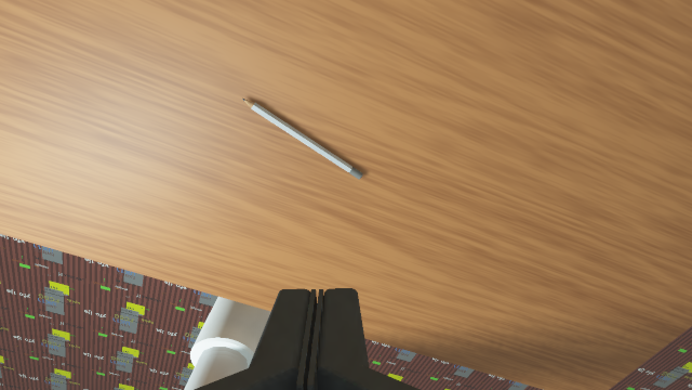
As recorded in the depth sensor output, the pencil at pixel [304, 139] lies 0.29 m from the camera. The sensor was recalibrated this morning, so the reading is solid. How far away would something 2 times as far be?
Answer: 0.58 m
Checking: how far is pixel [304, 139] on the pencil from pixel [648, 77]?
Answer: 0.297 m
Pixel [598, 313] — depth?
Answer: 0.393 m
